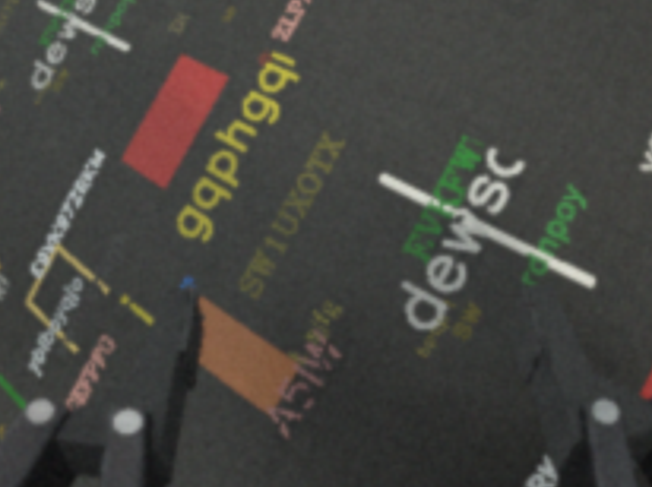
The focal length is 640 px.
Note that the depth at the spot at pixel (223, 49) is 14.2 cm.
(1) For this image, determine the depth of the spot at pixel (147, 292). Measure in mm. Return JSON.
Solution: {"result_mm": 139}
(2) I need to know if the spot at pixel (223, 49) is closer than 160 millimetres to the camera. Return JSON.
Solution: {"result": true}
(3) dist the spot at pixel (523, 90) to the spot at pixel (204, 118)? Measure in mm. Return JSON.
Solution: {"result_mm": 71}
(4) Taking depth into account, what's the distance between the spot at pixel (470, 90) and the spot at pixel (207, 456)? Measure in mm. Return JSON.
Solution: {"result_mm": 92}
